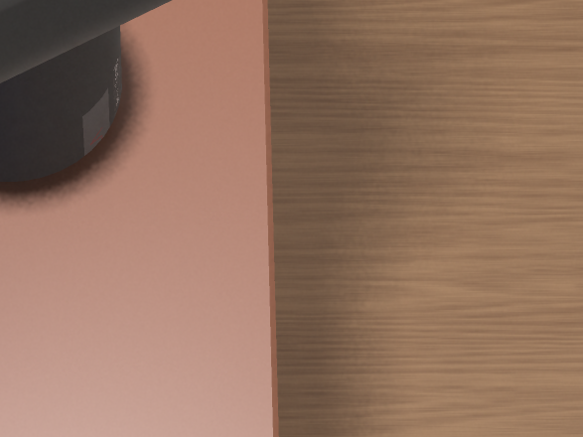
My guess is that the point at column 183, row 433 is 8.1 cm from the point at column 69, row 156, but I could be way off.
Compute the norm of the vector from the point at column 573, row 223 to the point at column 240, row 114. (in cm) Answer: 82.7 cm
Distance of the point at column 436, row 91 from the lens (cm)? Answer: 189.8 cm
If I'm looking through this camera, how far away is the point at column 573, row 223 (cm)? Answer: 185.8 cm
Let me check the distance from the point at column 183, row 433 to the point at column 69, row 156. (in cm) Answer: 10.5 cm
